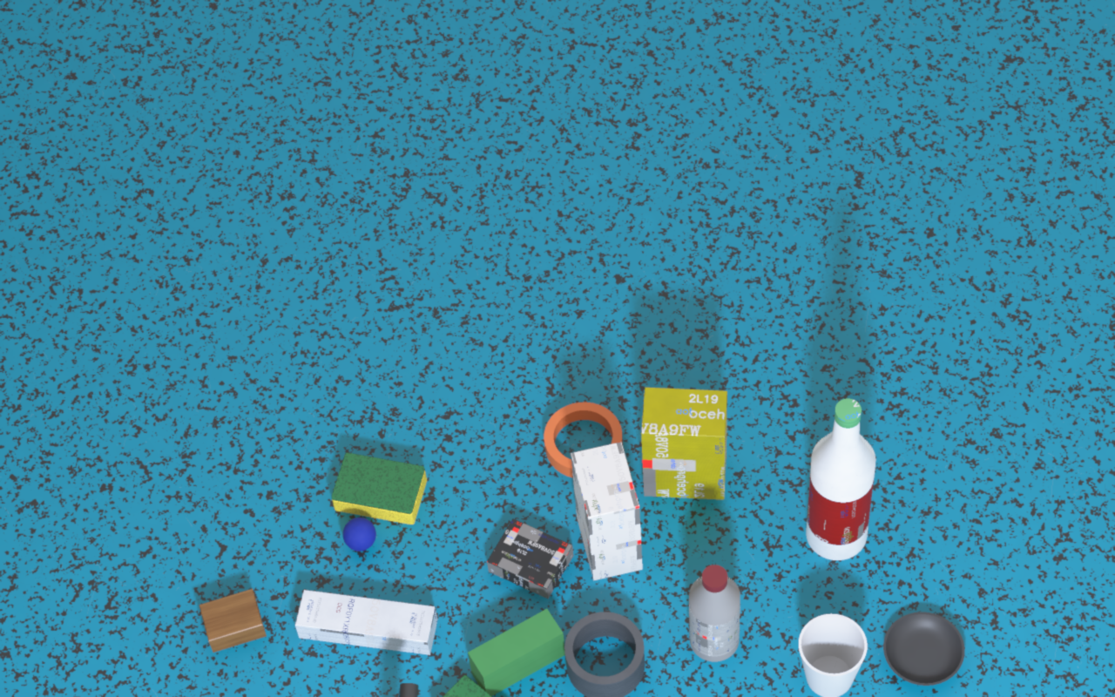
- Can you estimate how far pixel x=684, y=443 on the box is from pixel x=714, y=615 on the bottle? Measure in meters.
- 0.23 metres.
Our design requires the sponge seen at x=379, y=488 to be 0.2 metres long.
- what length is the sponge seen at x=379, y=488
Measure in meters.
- 0.11 metres.
